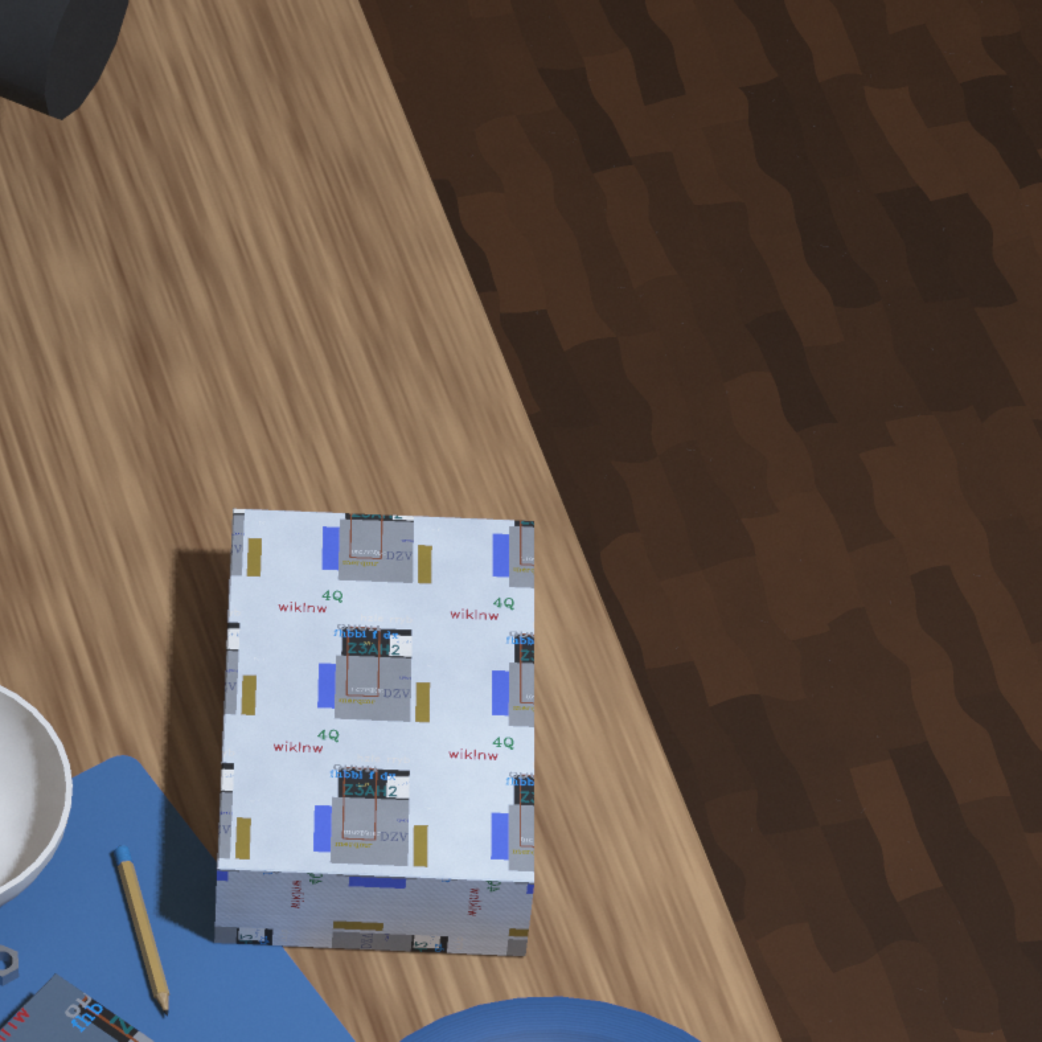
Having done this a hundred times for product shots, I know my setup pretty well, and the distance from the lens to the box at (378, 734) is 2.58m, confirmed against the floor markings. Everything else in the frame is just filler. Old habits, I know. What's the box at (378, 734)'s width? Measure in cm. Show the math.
Depth = 258.0 cm (from the question)
Endpoints: (224, 725), (533, 738)
Span in pixels = √((533 - 224)² + (738 - 725)²) = 309 px
Focal length ≈ 5340 px
Physical span = depth · span in pixels / focal length = 258.0 · 309 / 5340 = 14.9 cm
